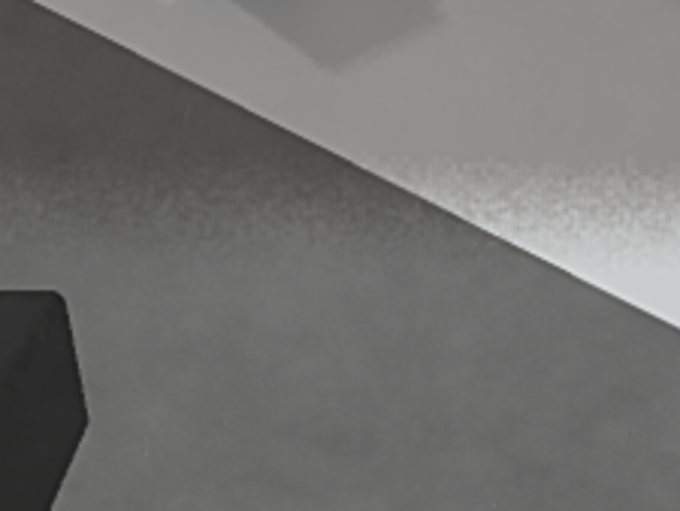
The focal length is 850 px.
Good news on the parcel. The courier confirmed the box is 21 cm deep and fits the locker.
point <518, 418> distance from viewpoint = 36 cm
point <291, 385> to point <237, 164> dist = 10 cm
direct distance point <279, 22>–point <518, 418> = 19 cm
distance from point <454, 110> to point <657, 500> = 20 cm
